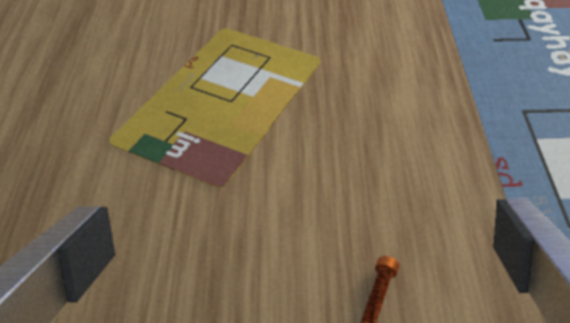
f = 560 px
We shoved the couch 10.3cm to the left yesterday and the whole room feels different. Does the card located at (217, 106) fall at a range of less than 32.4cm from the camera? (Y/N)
Y
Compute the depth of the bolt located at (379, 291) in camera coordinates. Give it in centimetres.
17.4cm
